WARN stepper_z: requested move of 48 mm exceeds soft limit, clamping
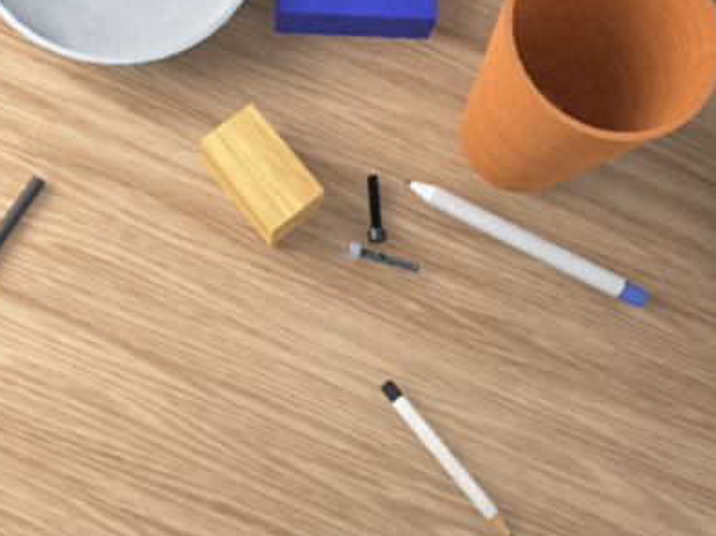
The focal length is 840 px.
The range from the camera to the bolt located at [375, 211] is 410 mm.
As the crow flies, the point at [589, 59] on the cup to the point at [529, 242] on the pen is 91 mm.
